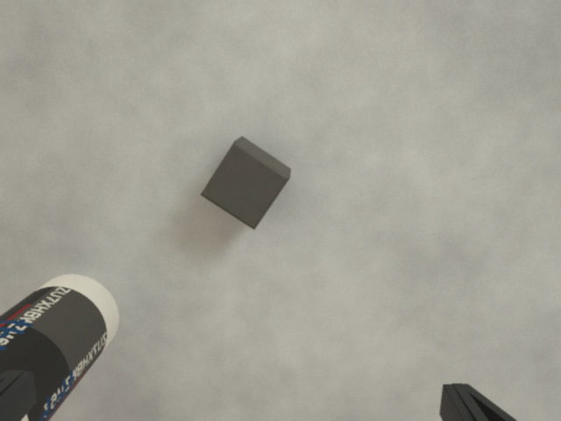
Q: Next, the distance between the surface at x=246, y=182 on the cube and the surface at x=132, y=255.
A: 3 in
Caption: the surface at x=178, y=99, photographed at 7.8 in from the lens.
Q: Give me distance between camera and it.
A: 7.8 in
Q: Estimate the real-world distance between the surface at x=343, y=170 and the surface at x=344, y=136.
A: 0.6 in
